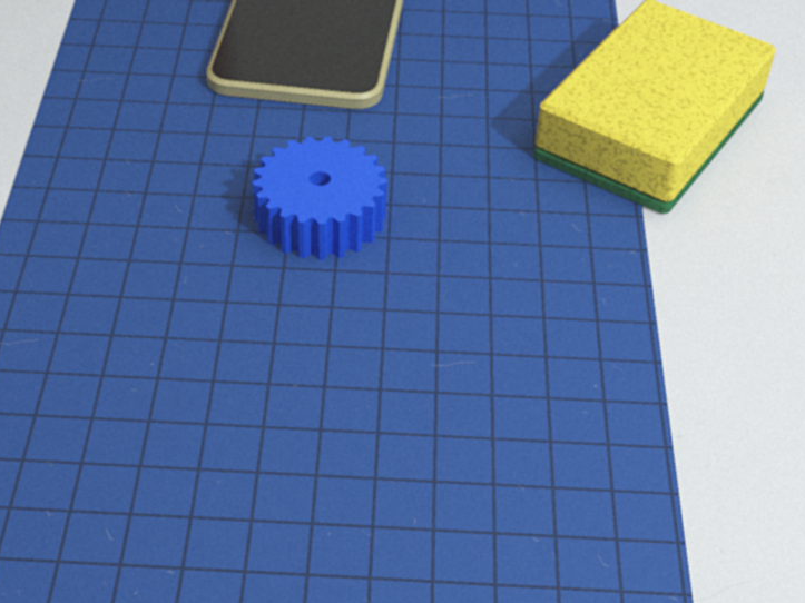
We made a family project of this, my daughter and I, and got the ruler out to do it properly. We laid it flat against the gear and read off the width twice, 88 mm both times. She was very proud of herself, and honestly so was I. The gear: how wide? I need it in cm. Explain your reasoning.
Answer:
Physical span: about 8.8 cm (as stated)
So the width is 8.8 cm.
